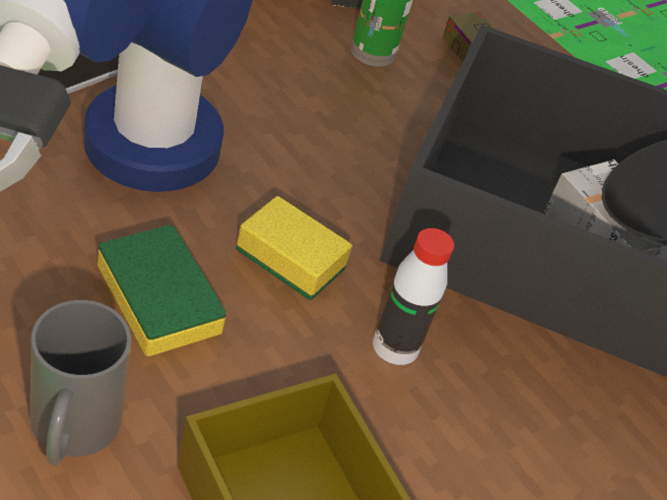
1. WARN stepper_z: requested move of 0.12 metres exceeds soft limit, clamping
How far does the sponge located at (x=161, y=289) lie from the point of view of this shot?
About 0.968 metres
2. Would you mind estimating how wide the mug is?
About 0.07 metres
